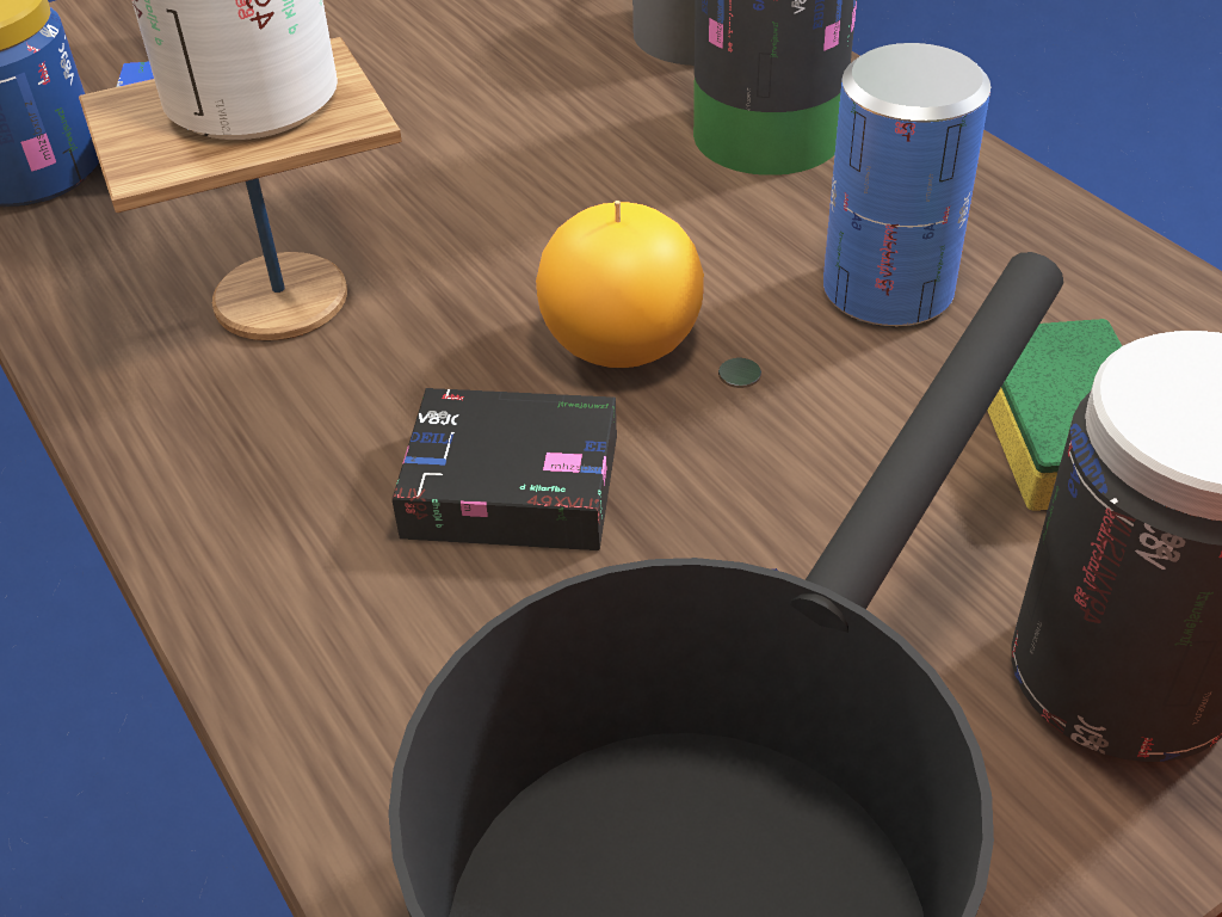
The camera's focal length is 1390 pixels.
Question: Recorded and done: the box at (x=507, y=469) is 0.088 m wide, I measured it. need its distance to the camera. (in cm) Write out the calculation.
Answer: True size = 8.8 cm (your figure)
Edge pixels: (403, 461), (609, 474)
Apparent size = sqrt((609 - 403)^2 + (474 - 461)^2) = 206 px
Distance = focal length * true size / apparent size = 1390 * 8.8 / 206 = 59.4 cm
